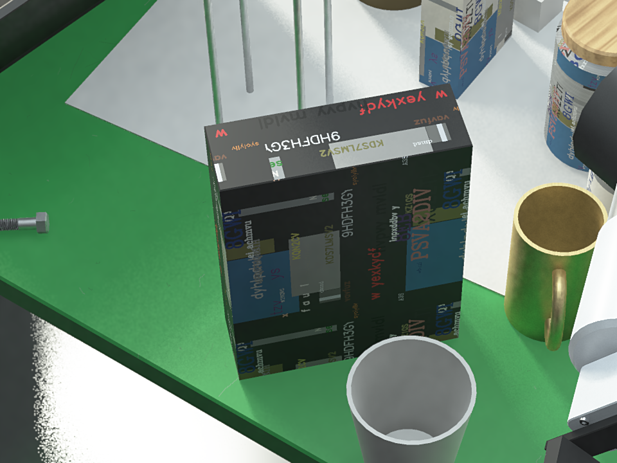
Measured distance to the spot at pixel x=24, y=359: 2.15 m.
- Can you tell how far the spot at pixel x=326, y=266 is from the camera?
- ~1.16 m
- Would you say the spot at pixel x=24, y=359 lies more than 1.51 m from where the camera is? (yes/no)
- yes
